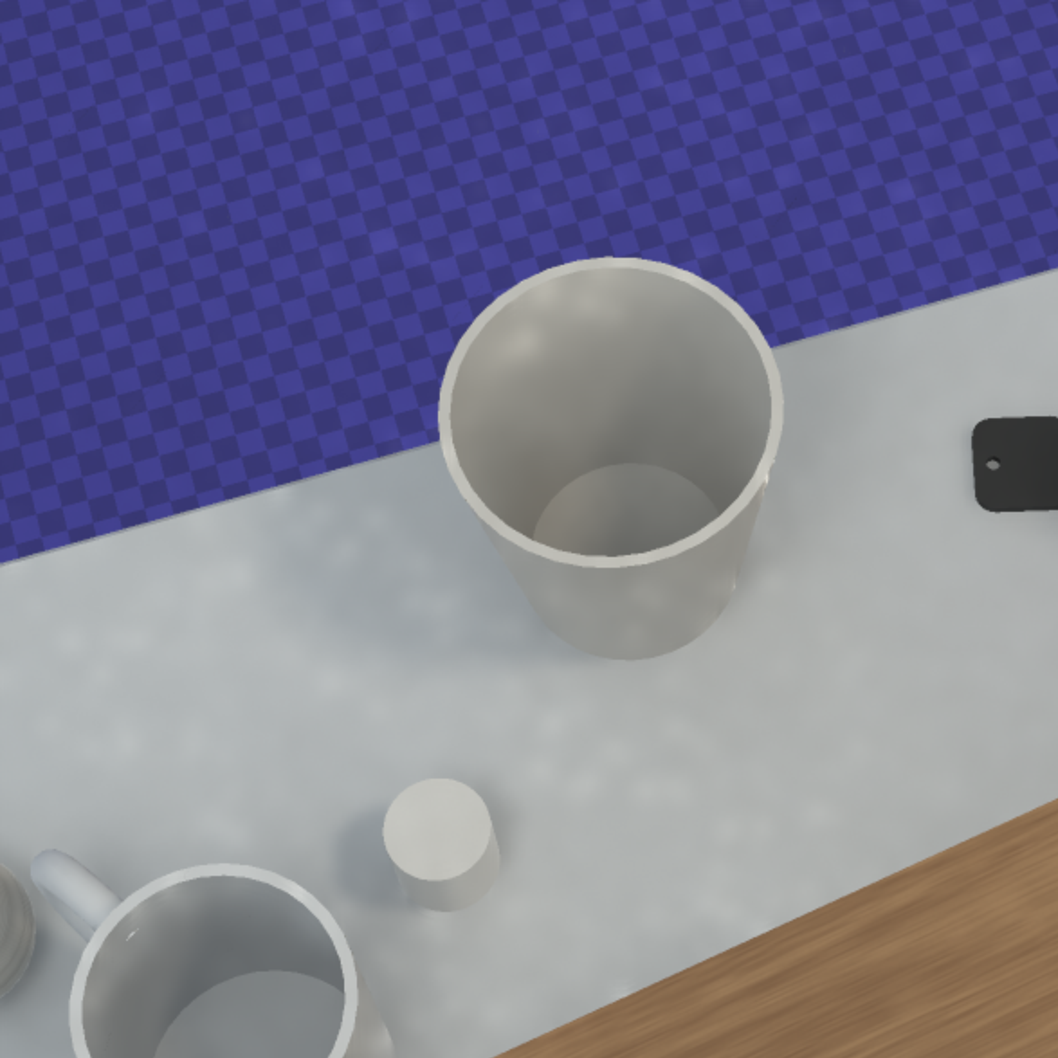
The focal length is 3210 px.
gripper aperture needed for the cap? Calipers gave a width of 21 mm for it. 21 mm
